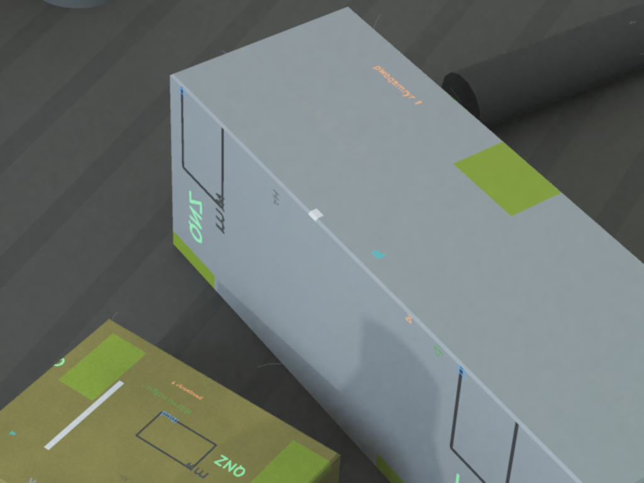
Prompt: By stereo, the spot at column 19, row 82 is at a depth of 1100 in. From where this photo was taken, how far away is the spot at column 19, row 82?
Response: Roughly 28.4 in. The 1100 in figure must have the wrong number or unit.

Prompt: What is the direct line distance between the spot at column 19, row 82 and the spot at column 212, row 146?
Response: 5.9 in

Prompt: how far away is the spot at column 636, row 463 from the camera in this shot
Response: 19.4 in

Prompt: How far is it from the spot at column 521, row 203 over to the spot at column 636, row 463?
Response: 4.1 in

